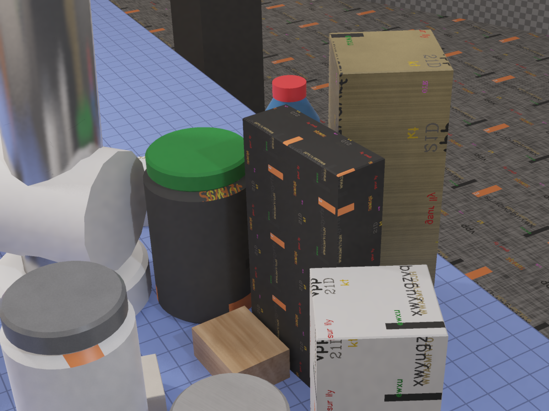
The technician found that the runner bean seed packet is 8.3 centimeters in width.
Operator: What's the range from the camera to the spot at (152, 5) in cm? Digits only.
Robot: 352.2
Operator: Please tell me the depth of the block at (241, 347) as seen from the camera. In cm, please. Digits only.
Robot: 59.7
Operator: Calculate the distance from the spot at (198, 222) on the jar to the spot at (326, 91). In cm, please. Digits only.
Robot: 217.1
